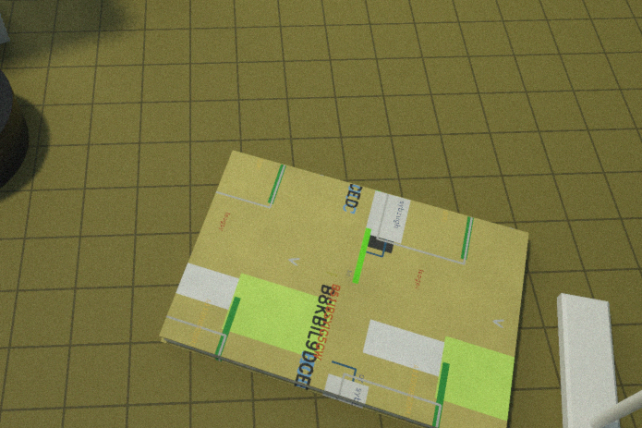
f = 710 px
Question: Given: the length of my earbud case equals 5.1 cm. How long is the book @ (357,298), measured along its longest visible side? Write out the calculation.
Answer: Distance: about 46.2 cm
Endpoints: (197, 238), (516, 344)
Apparent size = sqrt((516 - 197)^2 + (344 - 238)^2) = 336 px
True size = distance * apparent size / focal length = 46.2 * 336 / 710 = 21.9 cm
